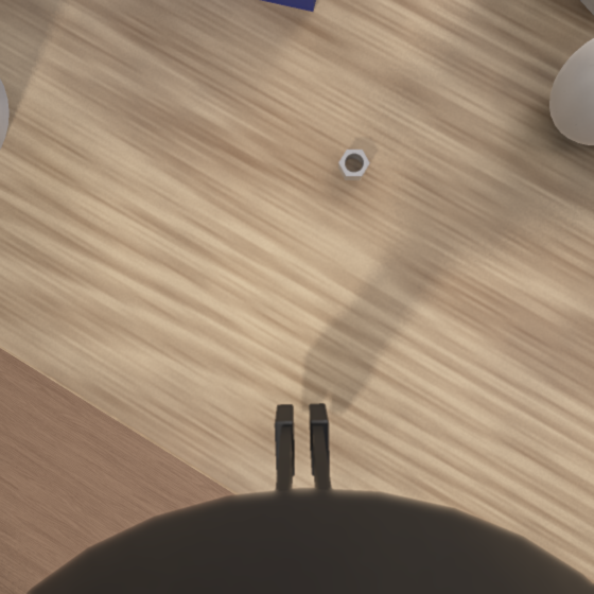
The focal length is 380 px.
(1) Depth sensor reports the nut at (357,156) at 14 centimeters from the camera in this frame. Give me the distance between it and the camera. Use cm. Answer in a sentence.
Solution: Seen from the camera, the nut at (357,156) lies at a depth of 14 centimetres.
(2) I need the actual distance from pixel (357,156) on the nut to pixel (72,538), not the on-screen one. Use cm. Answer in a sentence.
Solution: Going straight from pixel (357,156) on the nut to pixel (72,538) covers 130.4 centimetres.
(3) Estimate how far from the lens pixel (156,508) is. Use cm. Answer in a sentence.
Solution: The range from the camera to pixel (156,508) is 102.4 centimetres.
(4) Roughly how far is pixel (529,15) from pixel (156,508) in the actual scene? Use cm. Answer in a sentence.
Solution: Measured point to point, pixel (529,15) and pixel (156,508) are 120.4 centimetres apart.
